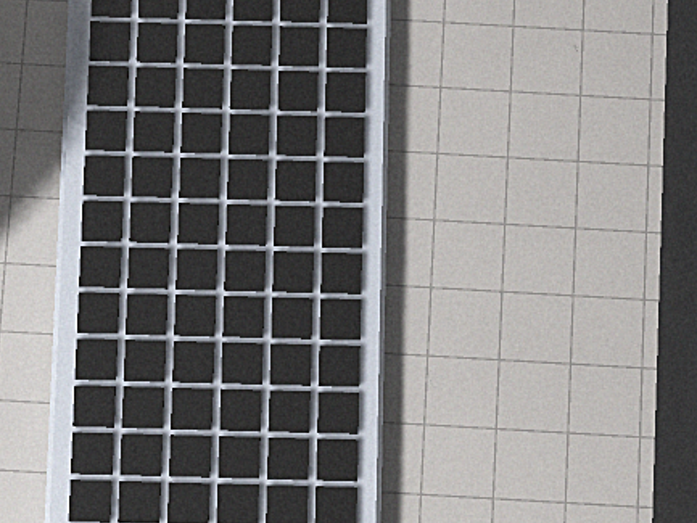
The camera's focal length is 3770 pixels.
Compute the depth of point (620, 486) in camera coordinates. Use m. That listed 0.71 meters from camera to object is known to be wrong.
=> 1.48 meters
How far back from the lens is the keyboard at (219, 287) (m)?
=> 1.48 meters
